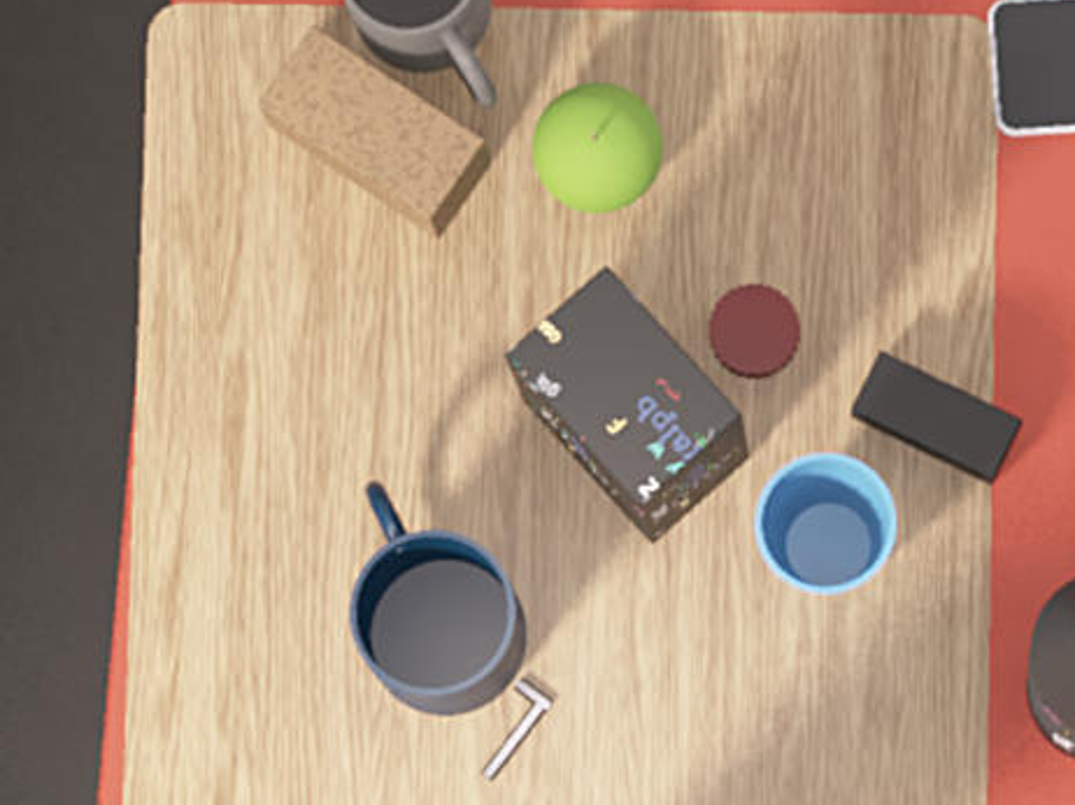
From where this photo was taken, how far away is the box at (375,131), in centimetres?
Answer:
383 cm
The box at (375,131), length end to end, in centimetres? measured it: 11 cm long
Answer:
11 cm
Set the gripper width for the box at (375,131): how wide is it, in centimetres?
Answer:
5 cm
